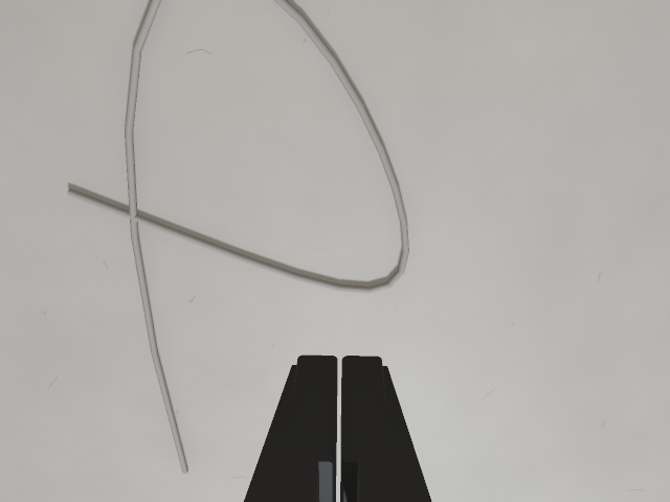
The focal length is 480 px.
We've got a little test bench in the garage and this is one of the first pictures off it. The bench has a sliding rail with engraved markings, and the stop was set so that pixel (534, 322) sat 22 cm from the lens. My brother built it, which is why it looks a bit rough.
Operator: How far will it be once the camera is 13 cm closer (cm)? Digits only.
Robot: 9
